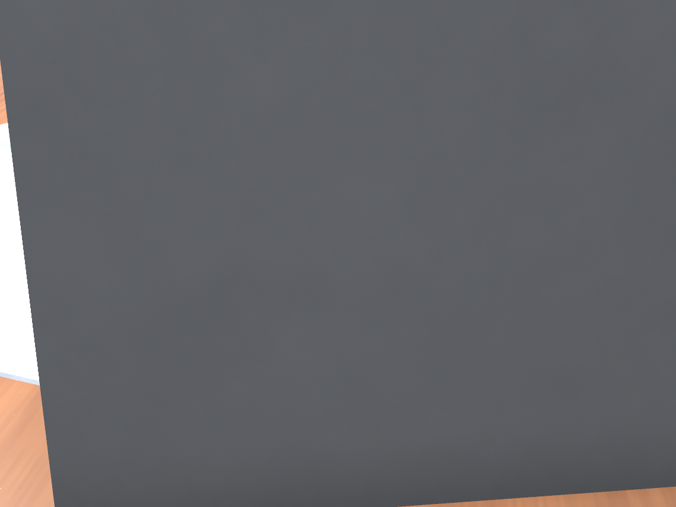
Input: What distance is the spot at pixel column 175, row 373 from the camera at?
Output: approximately 35.7 cm
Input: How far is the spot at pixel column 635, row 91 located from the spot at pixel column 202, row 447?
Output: approximately 21.7 cm
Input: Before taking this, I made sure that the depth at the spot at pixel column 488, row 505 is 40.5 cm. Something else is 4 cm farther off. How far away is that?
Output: 44.5 cm
